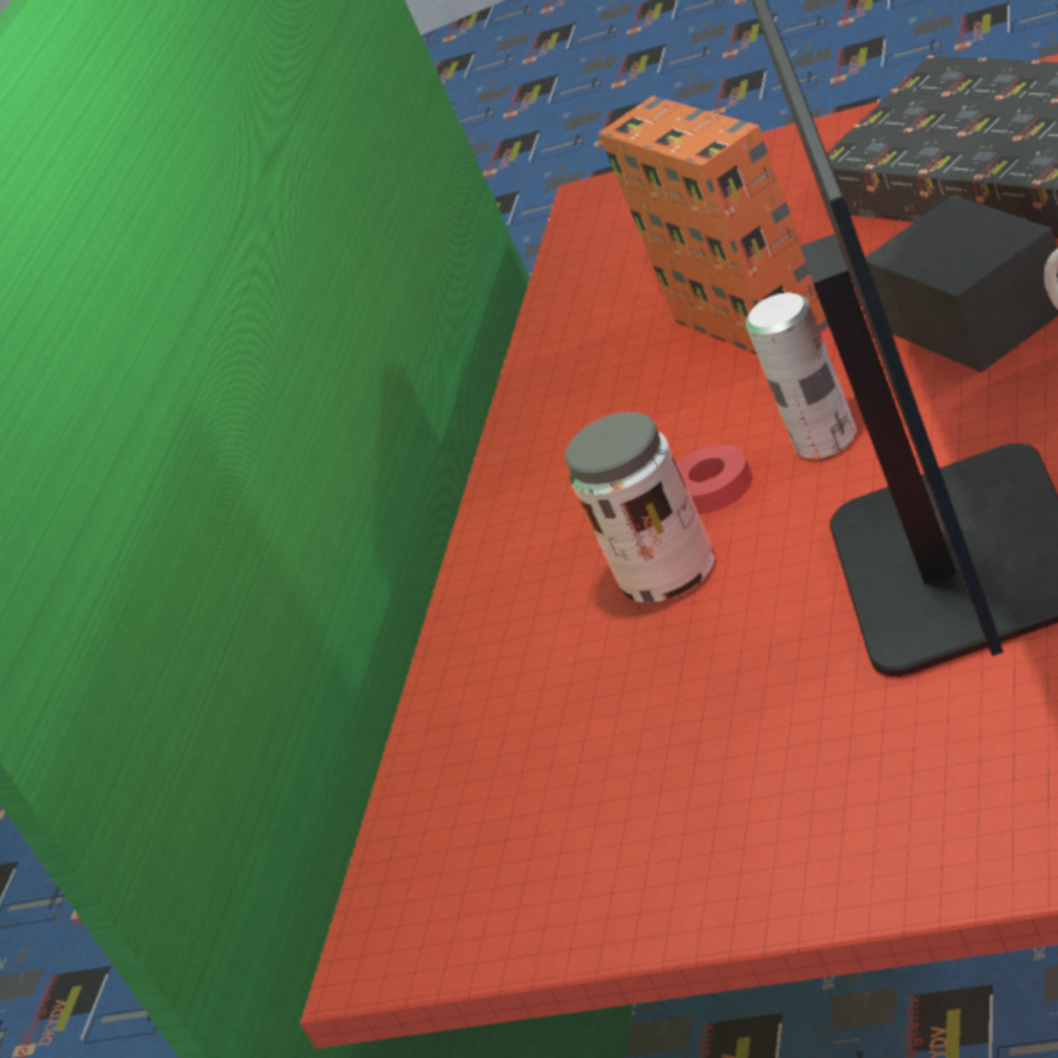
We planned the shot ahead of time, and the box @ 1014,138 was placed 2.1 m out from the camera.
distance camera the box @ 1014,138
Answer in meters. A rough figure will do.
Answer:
2.1 m
